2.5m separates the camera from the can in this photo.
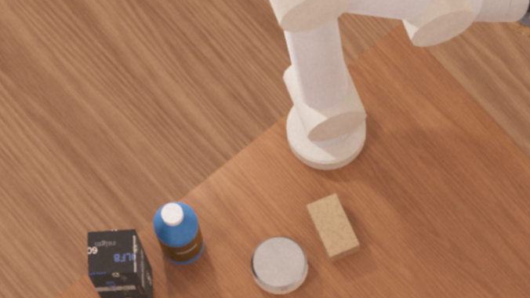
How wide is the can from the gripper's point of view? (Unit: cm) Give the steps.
Distance from the camera ≈ 250.0 cm, as given
Edge pixels: (251, 264), (306, 264)
Apparent size = 306 − 251 = 55 px
Focal length ≈ 1680 px
Real size = distance from the camera × apparent size / focal length = 250.0 × 55 / 1680 = 8.2 cm
